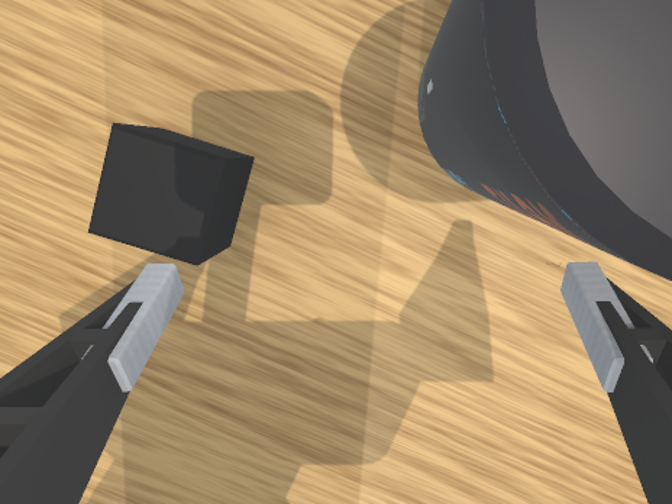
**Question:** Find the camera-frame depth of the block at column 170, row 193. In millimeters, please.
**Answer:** 143 millimetres

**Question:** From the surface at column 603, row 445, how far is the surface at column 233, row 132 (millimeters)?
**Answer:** 181 millimetres

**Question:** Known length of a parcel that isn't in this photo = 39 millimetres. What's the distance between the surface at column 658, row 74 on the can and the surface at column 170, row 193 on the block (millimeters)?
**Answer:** 127 millimetres

